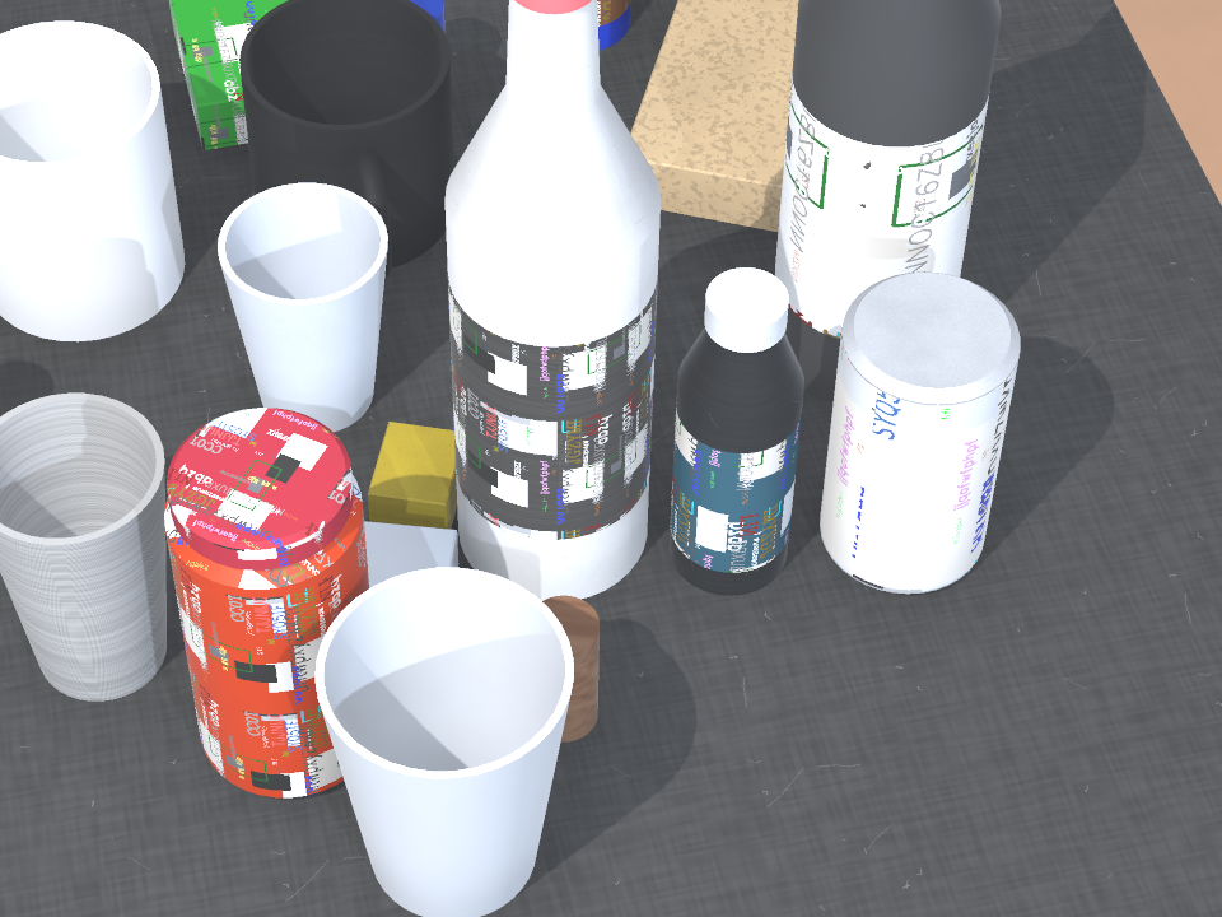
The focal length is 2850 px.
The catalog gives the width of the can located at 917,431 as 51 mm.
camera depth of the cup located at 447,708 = 817 mm.
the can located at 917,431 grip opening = 51 mm.
